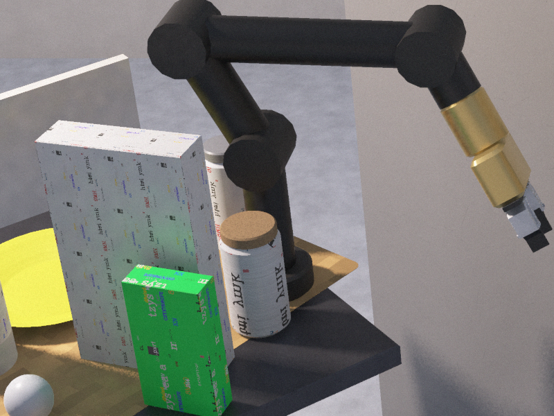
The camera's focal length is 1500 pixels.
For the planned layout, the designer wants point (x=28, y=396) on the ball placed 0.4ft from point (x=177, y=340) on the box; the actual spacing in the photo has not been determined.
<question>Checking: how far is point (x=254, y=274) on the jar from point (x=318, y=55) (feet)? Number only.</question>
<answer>0.9</answer>
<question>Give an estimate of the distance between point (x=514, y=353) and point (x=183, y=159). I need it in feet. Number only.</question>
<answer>2.6</answer>
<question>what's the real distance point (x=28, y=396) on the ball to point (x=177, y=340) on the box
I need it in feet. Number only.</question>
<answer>0.6</answer>
